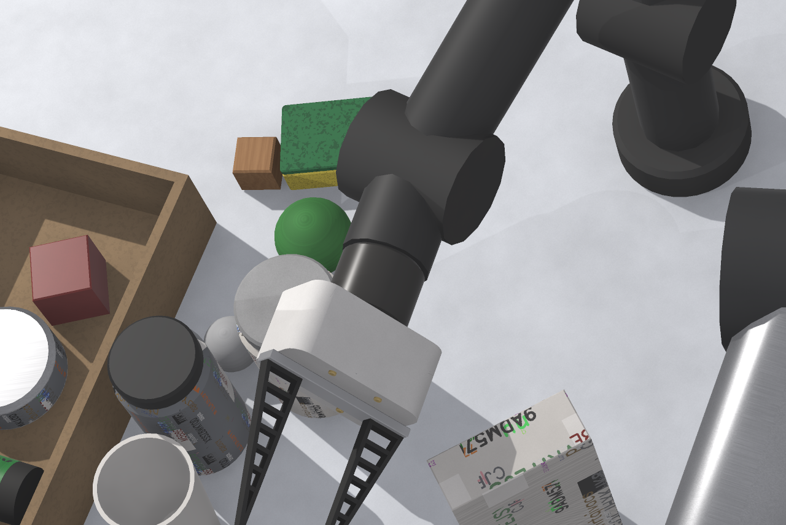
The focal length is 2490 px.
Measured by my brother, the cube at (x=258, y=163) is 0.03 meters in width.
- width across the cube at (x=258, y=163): 0.03 meters.
